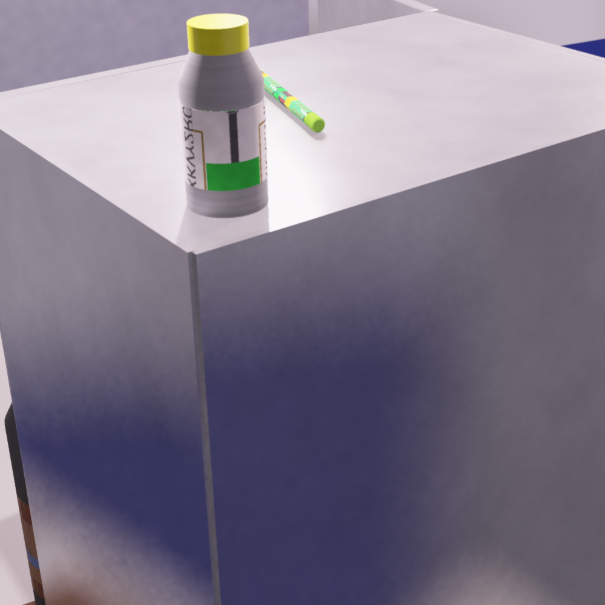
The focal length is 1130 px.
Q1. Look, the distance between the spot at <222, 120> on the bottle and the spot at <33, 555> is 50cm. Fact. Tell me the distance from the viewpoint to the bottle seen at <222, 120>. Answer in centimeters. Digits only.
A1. 41.3

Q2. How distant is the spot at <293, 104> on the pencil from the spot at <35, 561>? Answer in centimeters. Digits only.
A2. 43.9

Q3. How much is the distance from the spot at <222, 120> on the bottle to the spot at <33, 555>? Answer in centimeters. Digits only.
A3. 50

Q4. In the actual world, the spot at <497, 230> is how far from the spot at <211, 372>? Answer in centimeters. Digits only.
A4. 14.9

